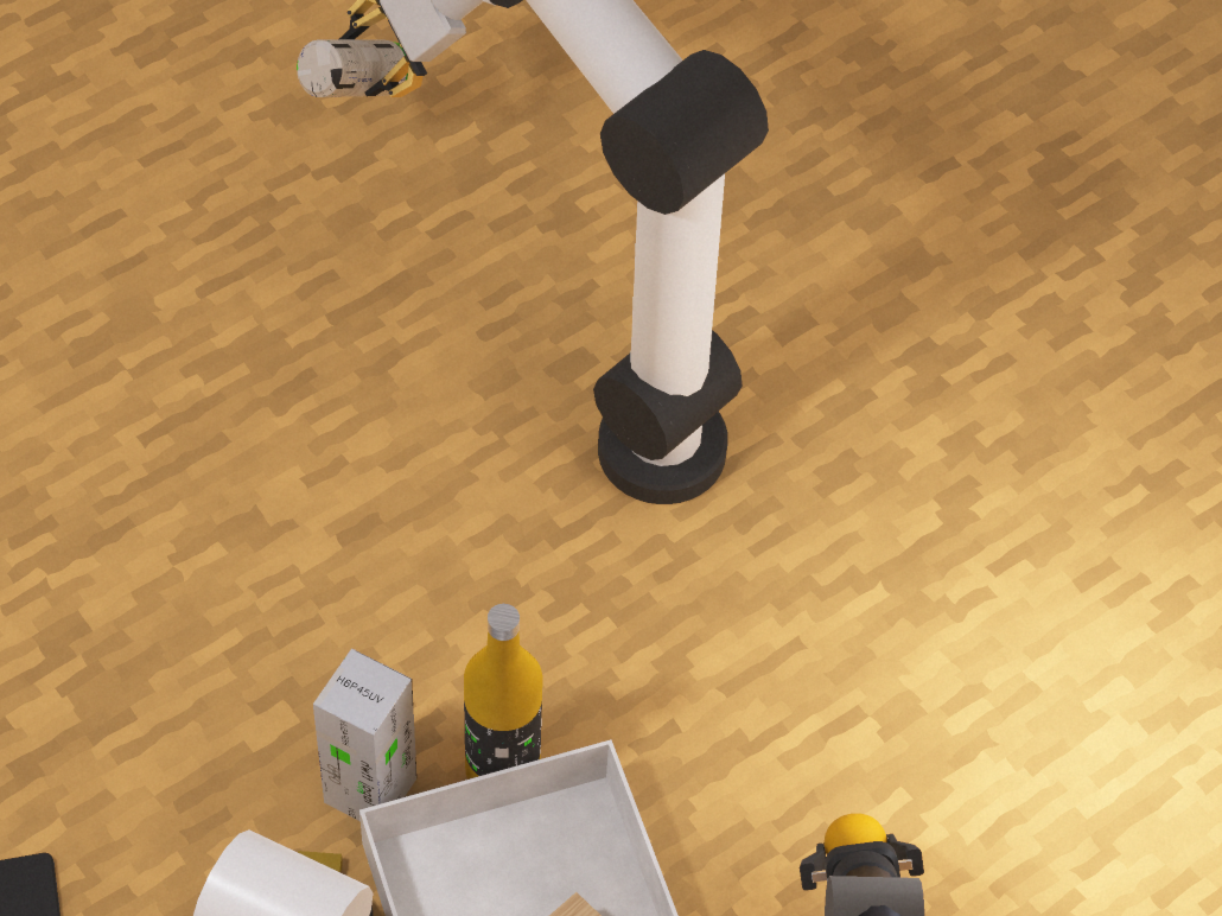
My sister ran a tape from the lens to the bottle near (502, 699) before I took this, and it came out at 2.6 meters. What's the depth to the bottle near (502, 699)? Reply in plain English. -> The distance from the camera to the bottle near (502, 699) is 2.6 meters.
